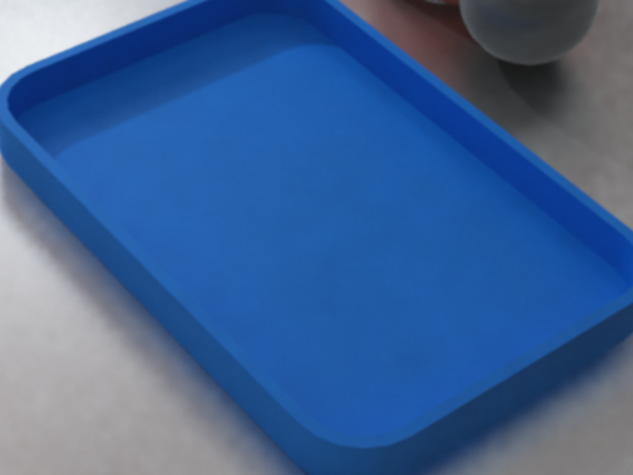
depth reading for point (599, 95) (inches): 32
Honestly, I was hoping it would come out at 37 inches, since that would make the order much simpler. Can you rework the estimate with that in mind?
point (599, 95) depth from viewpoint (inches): 32
